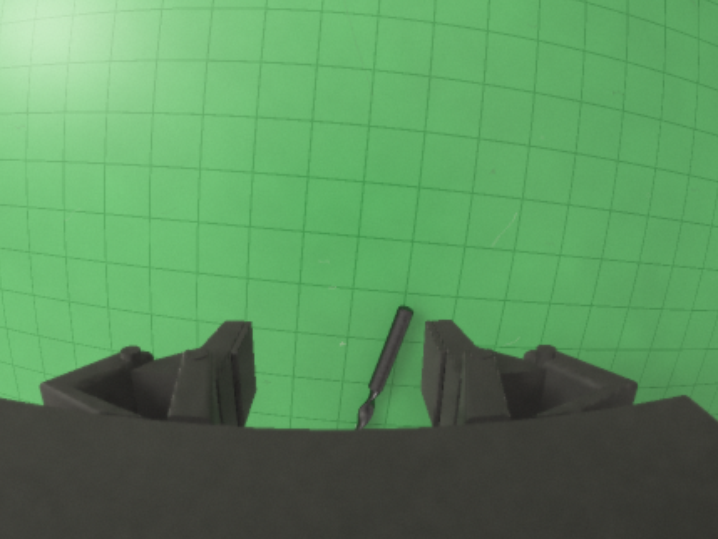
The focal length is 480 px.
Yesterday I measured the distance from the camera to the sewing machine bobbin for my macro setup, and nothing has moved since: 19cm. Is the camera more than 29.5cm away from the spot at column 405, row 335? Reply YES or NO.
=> NO
